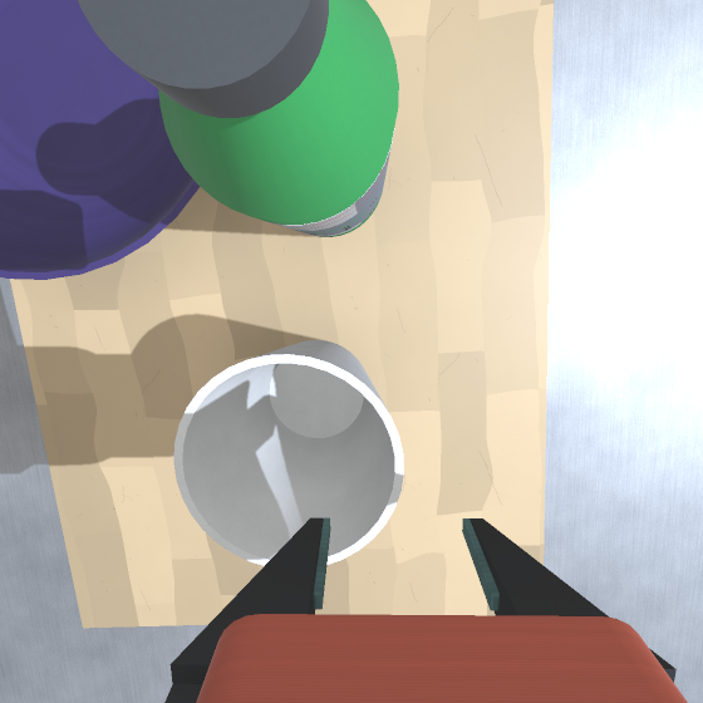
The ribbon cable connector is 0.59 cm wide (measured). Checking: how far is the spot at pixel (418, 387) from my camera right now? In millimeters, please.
Maybe 245mm.

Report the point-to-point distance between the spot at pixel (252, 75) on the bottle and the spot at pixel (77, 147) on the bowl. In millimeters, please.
About 212mm apart.

